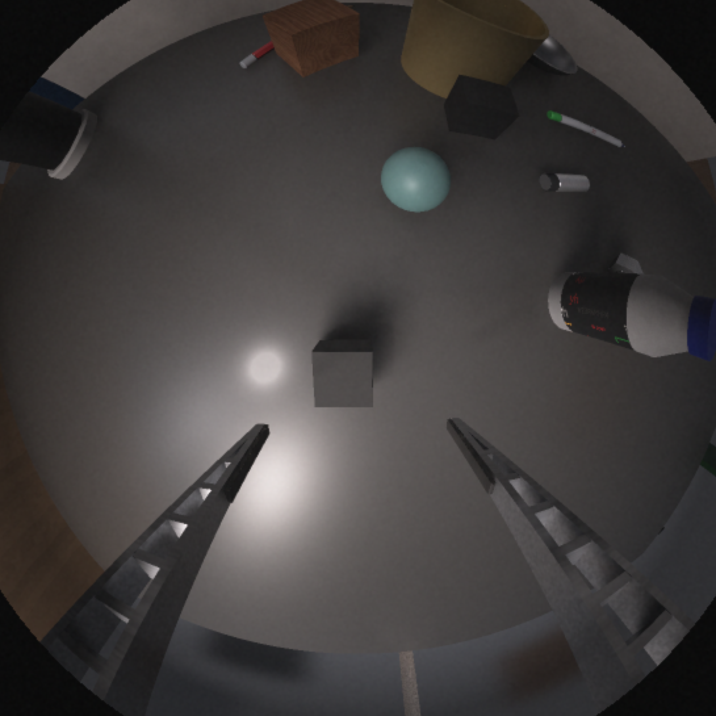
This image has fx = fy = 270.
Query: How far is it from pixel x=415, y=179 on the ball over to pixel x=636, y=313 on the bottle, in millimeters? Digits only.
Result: 135
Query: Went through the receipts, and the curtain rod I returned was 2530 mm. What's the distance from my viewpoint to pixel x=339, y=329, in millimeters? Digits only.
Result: 167
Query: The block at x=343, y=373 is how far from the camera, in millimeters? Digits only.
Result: 141
